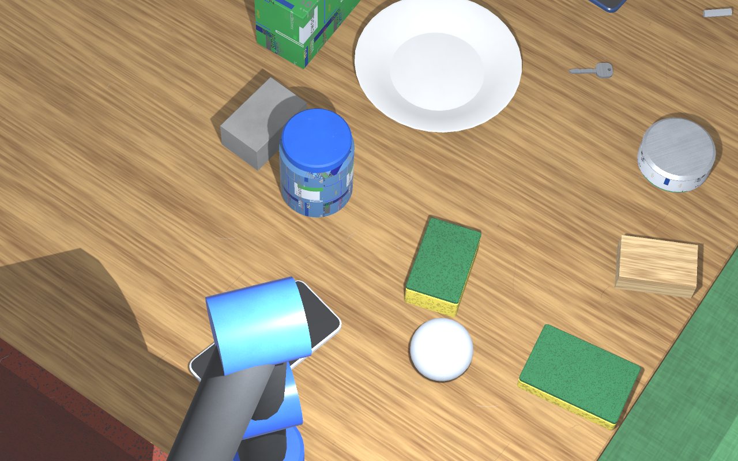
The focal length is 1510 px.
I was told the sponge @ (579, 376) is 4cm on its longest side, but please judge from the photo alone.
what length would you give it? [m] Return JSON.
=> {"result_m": 0.11}
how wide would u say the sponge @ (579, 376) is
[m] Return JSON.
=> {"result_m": 0.08}
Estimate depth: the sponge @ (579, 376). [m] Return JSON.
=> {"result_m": 1.59}
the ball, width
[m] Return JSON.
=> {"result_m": 0.06}
